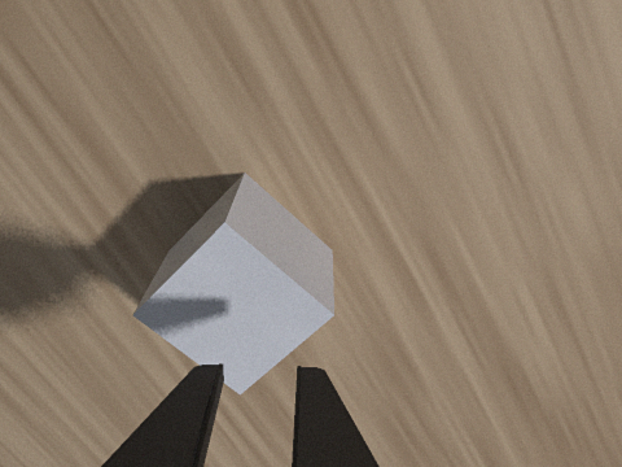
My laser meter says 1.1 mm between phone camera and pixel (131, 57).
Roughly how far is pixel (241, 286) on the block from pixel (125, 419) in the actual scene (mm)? 106 mm
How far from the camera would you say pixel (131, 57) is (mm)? 1.1 mm can't be right. It looks like about 156 mm.
